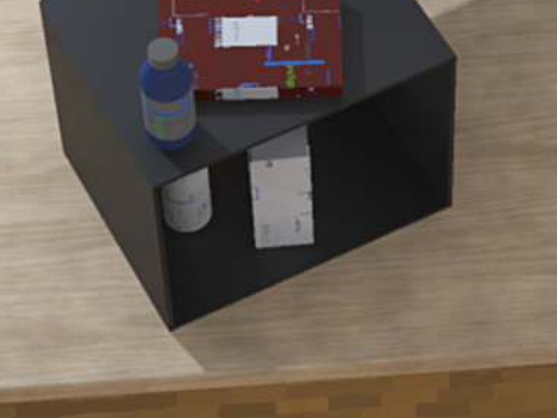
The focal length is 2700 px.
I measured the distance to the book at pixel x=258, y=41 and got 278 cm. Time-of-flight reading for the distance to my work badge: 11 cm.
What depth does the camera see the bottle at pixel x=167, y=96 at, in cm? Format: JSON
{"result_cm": 265}

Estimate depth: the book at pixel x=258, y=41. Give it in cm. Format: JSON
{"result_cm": 278}

